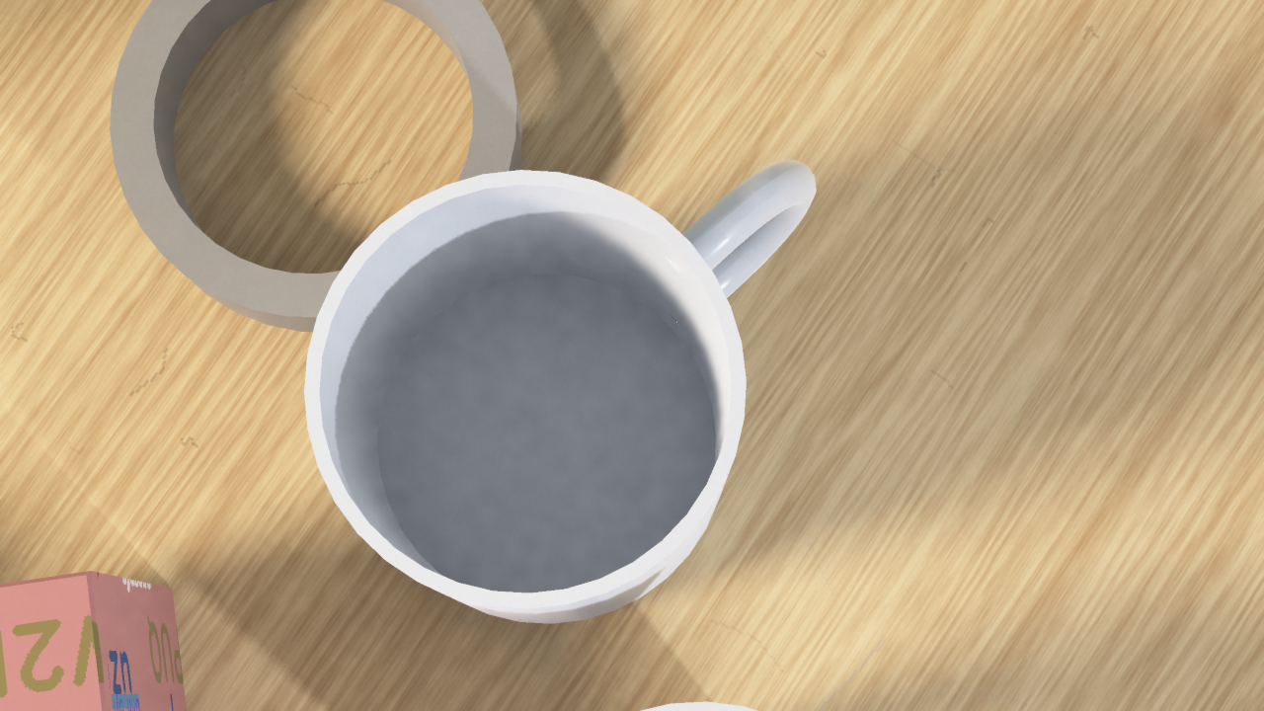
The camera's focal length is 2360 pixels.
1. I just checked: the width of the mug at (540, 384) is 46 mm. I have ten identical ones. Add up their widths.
460 mm.
